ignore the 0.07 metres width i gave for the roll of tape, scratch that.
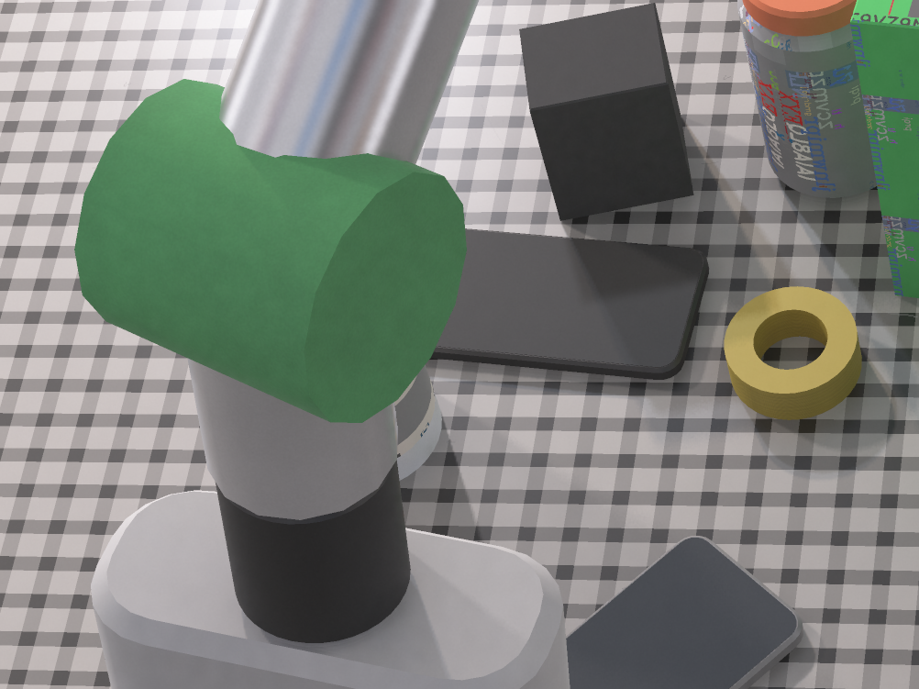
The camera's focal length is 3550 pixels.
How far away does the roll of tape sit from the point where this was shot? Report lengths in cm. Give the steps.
True span ~ 5.6 cm
Opposite edges: (728, 366), (857, 340)
Apparent span = sqrt((857 - 728)**2 + (366 - 340)**2) = 132 px
Distance from the camera = focal length * true span / apparent span = 3550 * 5.6 / 132 = 150.6 cm
